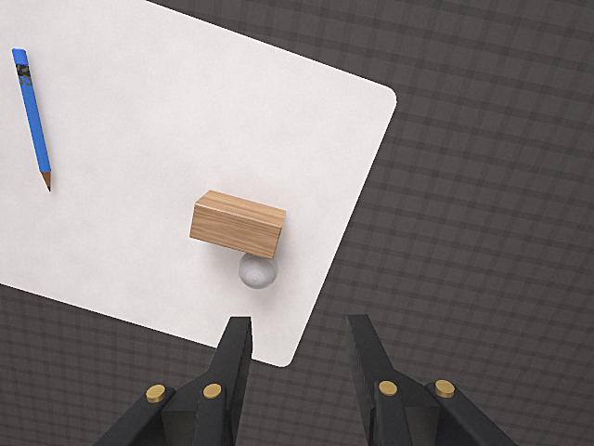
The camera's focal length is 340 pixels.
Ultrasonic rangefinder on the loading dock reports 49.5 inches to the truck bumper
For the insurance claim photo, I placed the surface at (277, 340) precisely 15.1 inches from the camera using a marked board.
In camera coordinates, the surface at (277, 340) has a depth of 15.1 inches.
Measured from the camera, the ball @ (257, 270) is 12.2 inches away.
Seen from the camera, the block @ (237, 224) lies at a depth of 11.3 inches.
